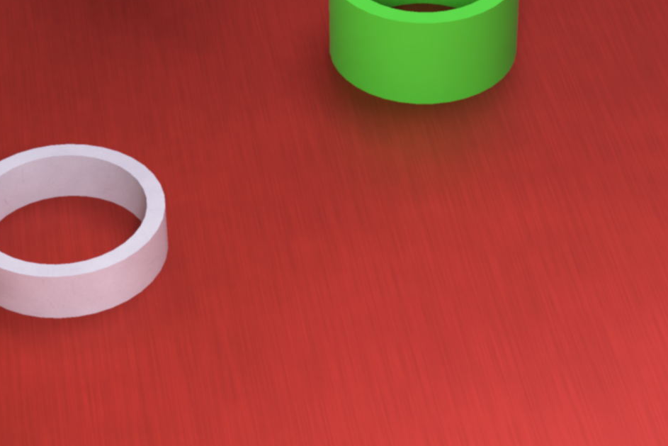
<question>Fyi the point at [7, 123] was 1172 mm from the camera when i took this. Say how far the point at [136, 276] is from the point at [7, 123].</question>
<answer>142 mm</answer>
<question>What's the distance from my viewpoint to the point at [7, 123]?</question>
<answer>1172 mm</answer>
